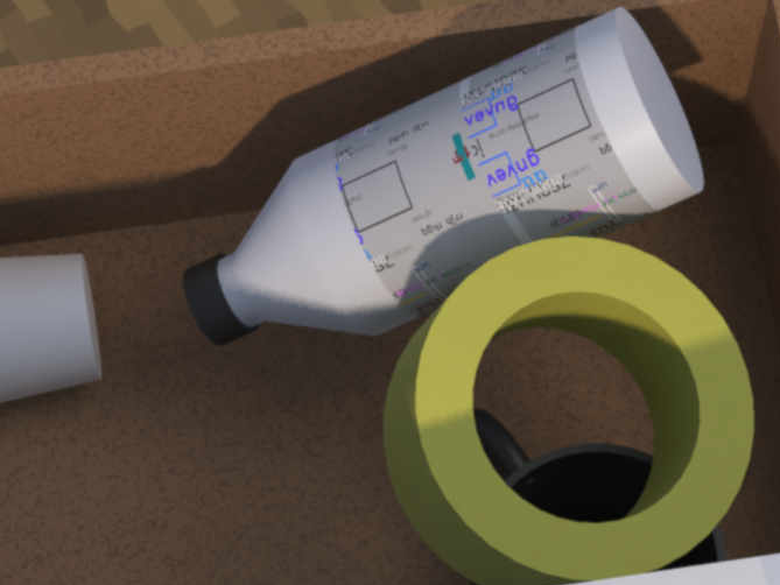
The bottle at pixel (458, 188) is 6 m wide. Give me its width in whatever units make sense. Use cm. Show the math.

6 m can't be right, so I'll go by the picture.
Distance from the camera: about 91.5 cm
Endpoints: (392, 113), (467, 275)
Size in pixels = sqrt((467 - 392)^2 + (275 - 113)^2) = 179 px
Focal length: about 2730 px
Real size = distance from the camera * size in pixels / focal length = 91.5 * 179 / 2730 = 6.0 cm
